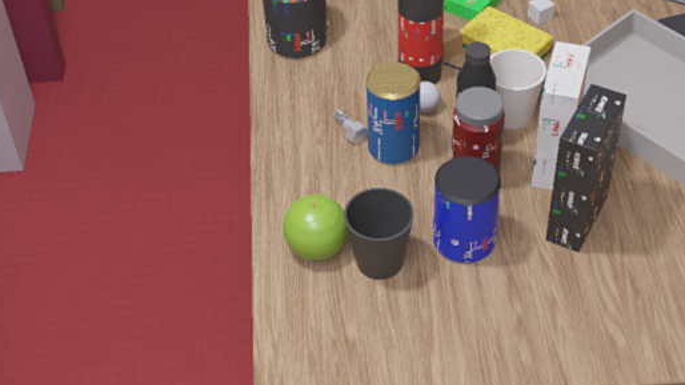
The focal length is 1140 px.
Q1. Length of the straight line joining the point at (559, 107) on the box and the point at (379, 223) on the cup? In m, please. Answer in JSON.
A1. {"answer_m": 0.25}

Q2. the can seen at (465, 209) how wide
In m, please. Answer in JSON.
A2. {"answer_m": 0.07}

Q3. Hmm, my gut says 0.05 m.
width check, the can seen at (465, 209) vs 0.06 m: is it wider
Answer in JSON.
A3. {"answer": true}

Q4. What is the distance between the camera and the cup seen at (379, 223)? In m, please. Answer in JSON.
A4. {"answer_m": 1.34}

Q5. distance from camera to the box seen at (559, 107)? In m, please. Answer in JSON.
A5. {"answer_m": 1.3}

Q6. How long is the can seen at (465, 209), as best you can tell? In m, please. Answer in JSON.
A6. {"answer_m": 0.12}

